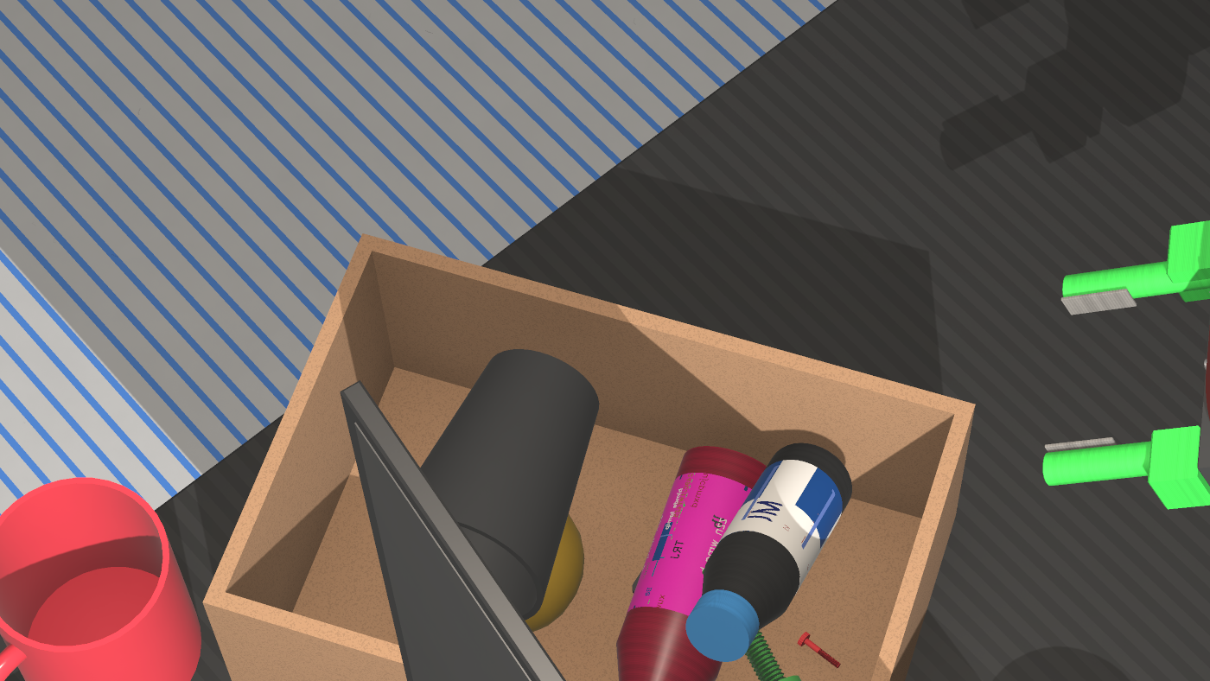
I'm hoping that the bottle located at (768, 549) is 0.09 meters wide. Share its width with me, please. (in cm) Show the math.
Distance from the camera ~ 133.6 cm
Endpoints: (727, 529), (805, 576)
Apparent span = sqrt((805 - 727)**2 + (576 - 529)**2) = 91 px
Focal length ~ 2950 px
Actual span = distance from the camera * apparent span / focal length = 133.6 * 91 / 2950 = 4.1 cm
